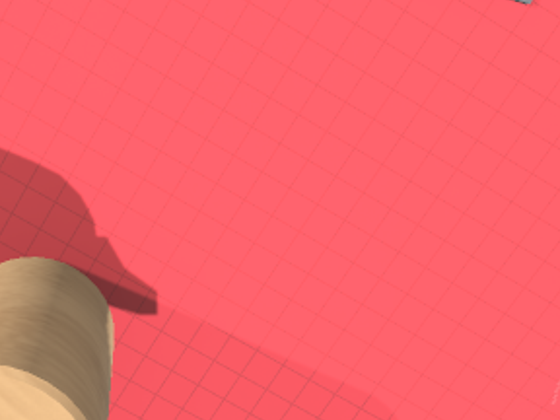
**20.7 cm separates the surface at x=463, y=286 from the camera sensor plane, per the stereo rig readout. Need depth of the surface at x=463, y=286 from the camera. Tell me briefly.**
20.7 cm, going by the figure you gave.

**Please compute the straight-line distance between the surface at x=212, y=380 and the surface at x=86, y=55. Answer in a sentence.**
It comes to 9.2 cm.

